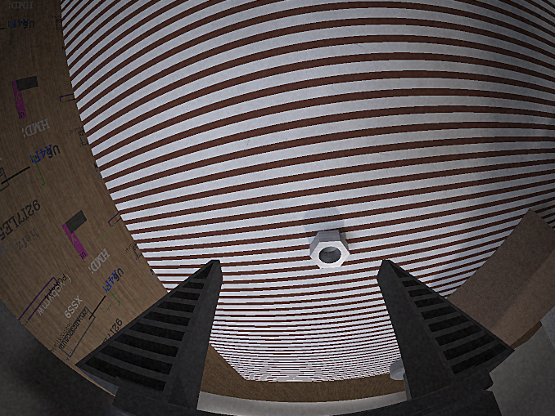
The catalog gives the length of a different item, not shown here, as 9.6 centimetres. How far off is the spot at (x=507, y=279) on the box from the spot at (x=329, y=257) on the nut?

18.9 centimetres

